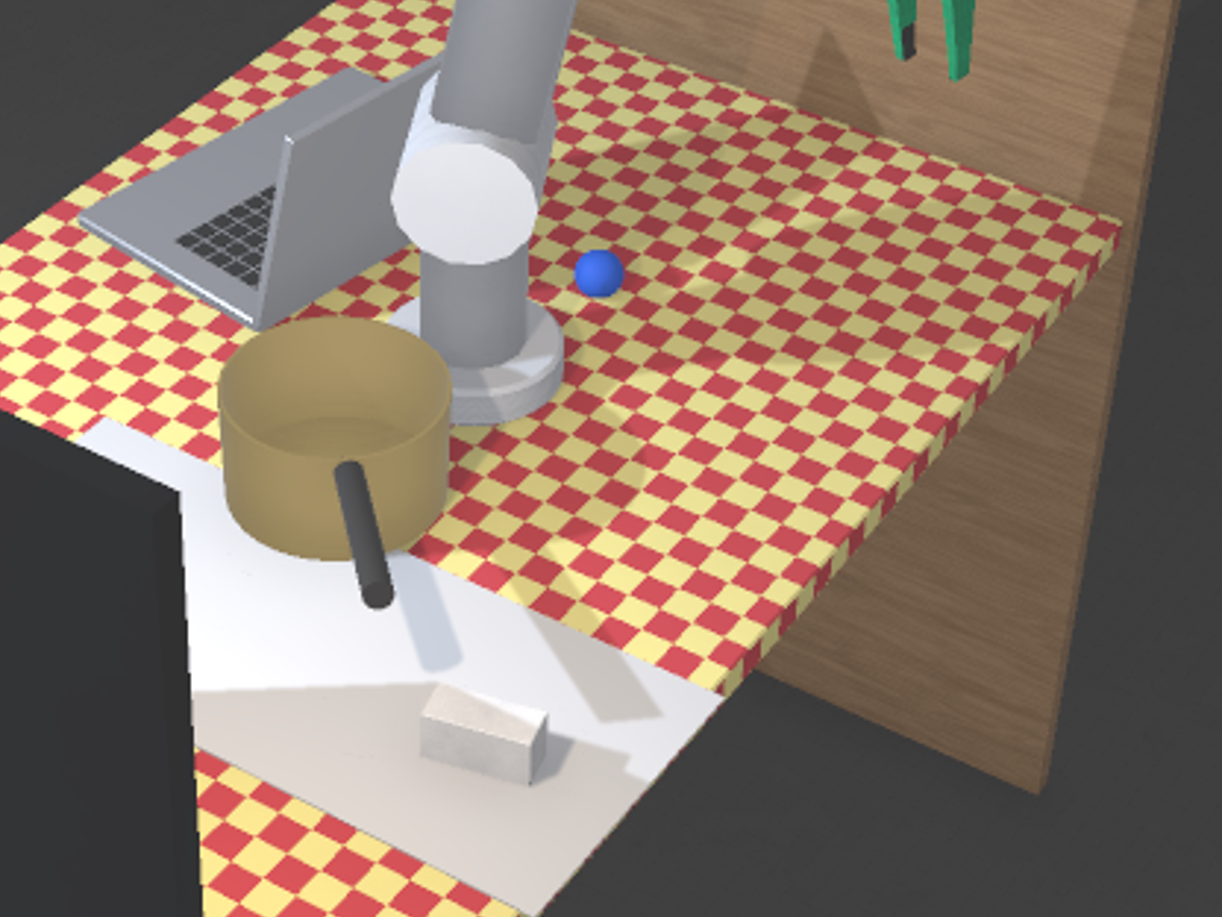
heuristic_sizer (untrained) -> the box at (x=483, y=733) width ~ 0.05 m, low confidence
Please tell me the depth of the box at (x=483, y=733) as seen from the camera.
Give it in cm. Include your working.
Actual size ≈ 4.6 cm
Endpoints: (473, 767), (492, 699)
Apparent size = √((492 - 473)² + (767 - 699)²) = 71 px
Focal length ≈ 3070 px
Depth = focal length · actual size / apparent size = 3070 · 4.6 / 71 = 198.9 cm
